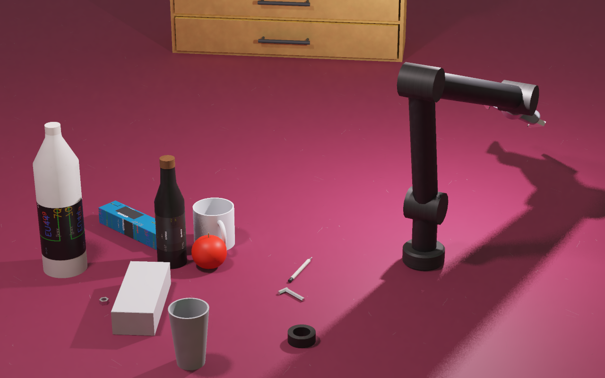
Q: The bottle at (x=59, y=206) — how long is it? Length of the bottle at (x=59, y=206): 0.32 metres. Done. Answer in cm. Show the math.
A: Real size = 32.0 cm (given)
Answer: 32.0 cm
